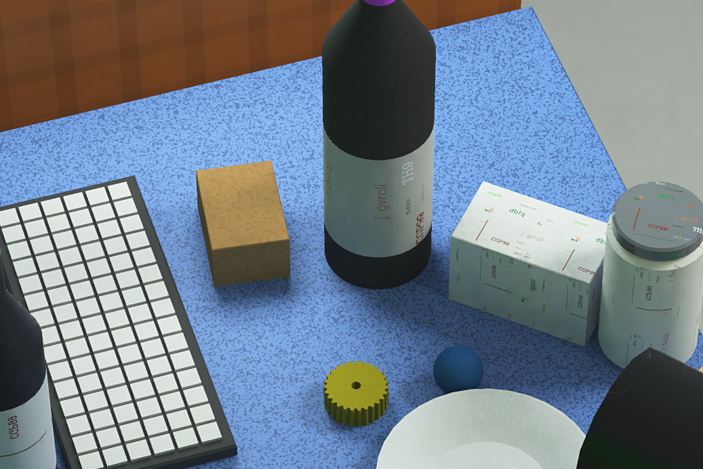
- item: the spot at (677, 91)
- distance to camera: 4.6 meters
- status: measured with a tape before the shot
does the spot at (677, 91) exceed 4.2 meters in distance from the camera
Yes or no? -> Yes
